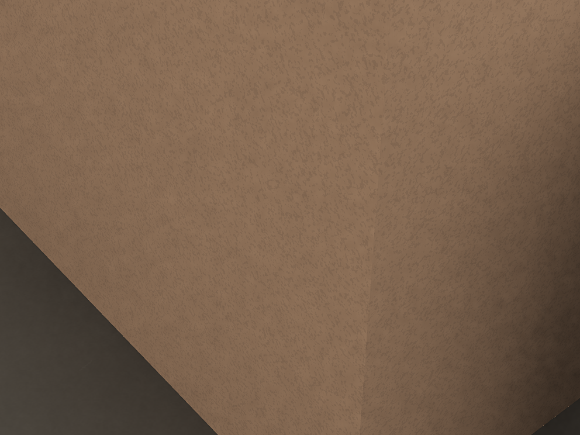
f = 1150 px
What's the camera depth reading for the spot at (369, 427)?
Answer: 9.9 in.
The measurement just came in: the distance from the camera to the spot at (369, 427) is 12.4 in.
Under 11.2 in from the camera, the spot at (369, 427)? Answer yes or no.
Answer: No.
